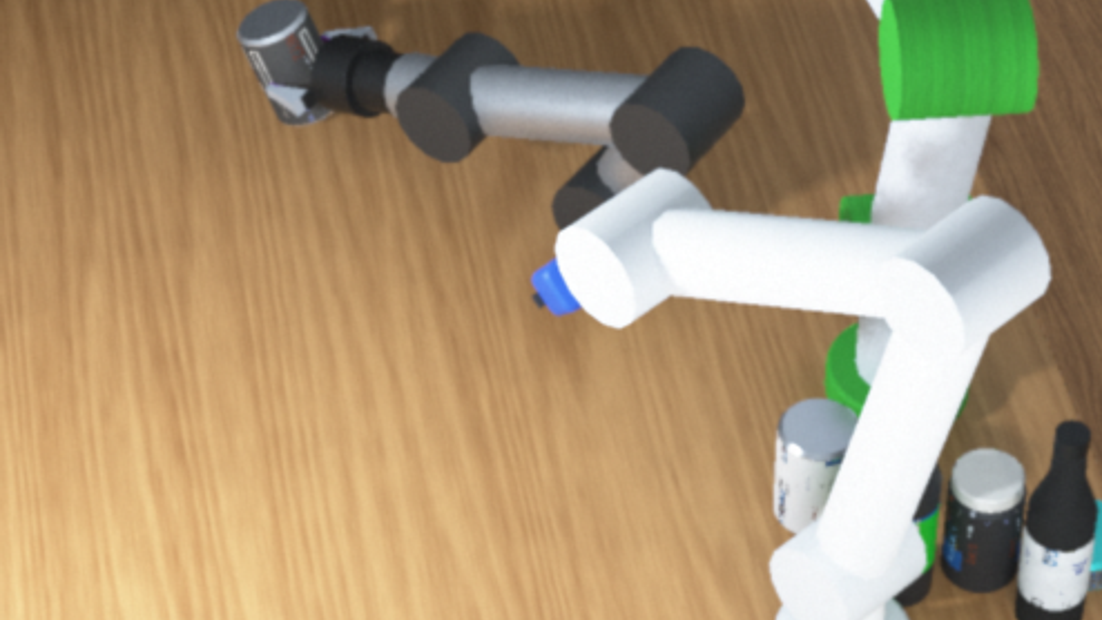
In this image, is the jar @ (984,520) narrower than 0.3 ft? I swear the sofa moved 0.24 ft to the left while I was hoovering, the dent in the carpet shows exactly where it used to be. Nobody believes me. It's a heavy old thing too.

yes

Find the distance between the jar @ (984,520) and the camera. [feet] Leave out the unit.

9.7

